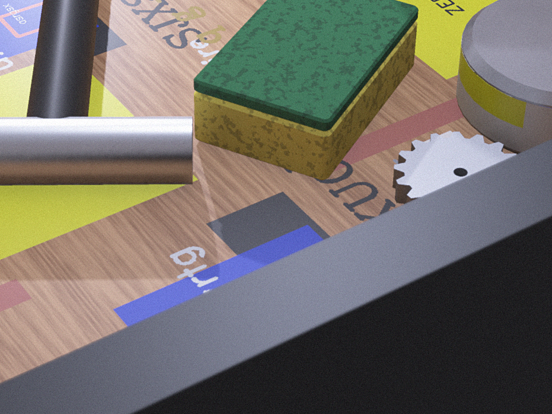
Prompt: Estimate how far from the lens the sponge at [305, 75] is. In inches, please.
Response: 26.3

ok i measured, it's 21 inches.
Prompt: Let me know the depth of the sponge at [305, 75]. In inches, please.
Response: 21

